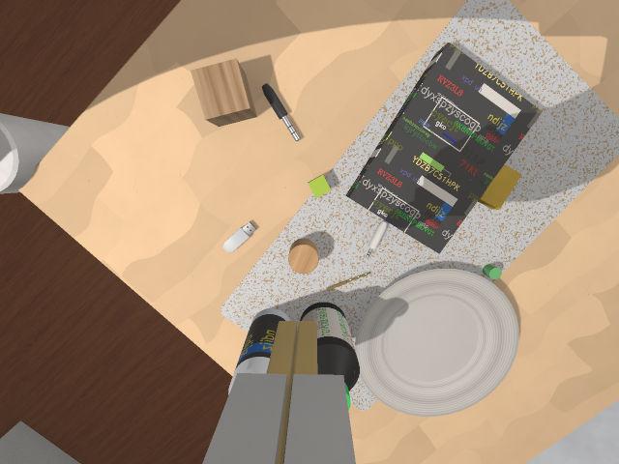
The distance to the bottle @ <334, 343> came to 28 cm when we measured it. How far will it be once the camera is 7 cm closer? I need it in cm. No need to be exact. 21
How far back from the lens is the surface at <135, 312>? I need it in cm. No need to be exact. 129
